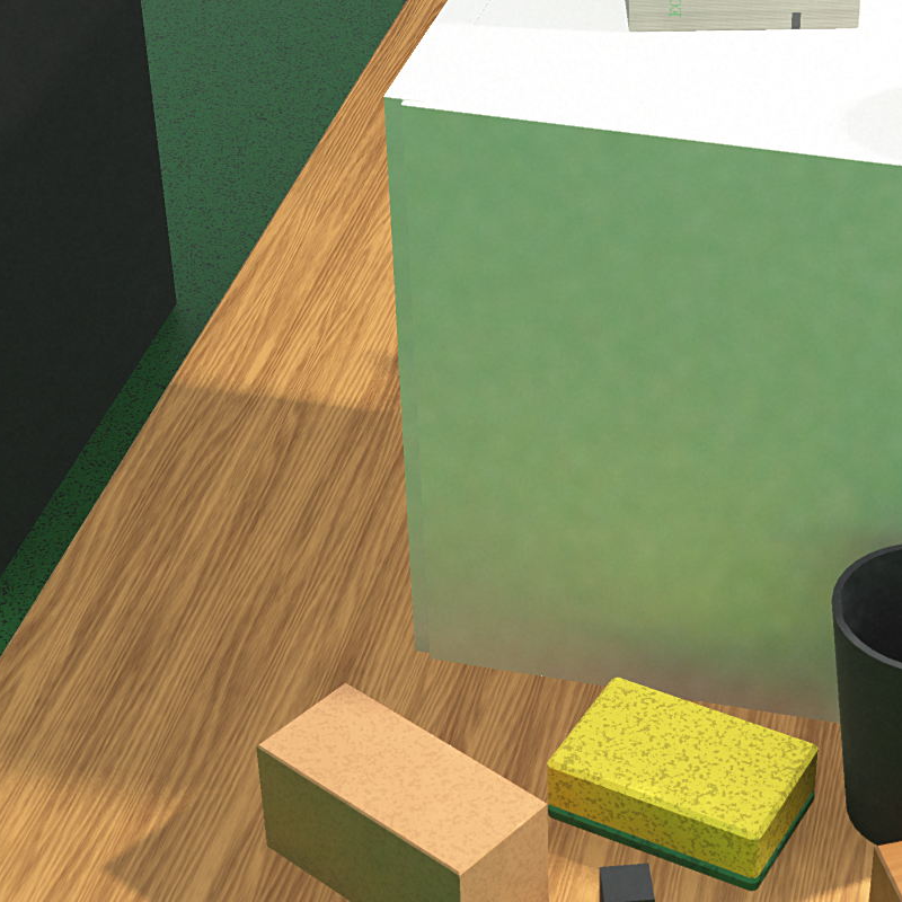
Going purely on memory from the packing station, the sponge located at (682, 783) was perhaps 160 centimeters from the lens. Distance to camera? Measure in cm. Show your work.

Physical size ~ 9.5 cm
Edges: (566, 738), (798, 823)
Apparent size = sqrt((798 - 566)**2 + (823 - 738)**2) = 247 px
Focal length ~ 2440 px
Distance from the camera = focal length * physical size / apparent size = 2440 * 9.5 / 247 = 93.8 cm
